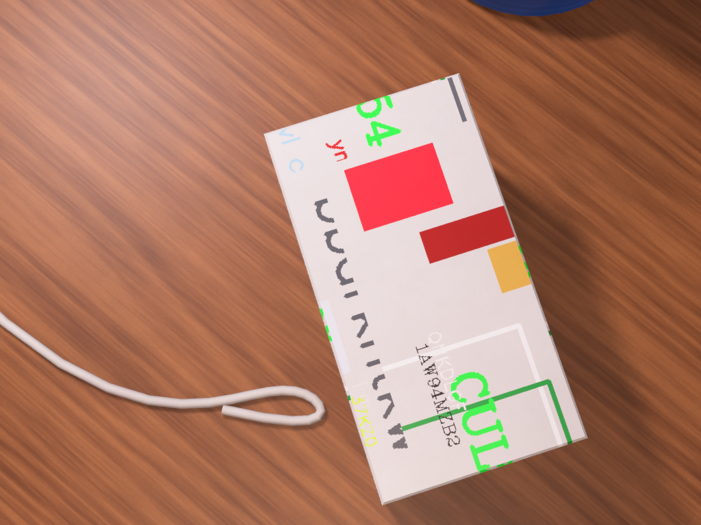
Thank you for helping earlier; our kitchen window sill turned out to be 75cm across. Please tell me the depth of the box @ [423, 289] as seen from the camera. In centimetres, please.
Roughly 34.9 cm.
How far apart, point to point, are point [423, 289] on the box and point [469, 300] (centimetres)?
Roughly 1.5 cm.
